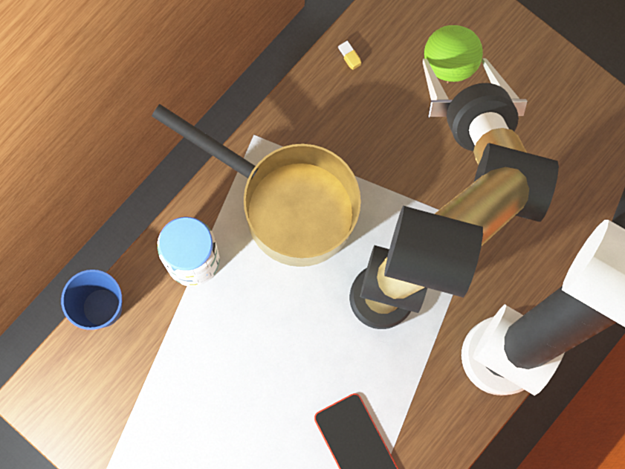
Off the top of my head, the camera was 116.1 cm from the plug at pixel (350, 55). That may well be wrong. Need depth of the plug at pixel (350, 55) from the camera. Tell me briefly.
The camera sees the plug at pixel (350, 55) at a depth of 165 cm.
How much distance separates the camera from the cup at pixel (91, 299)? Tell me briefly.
The cup at pixel (91, 299) sits 157.4 cm from the camera.
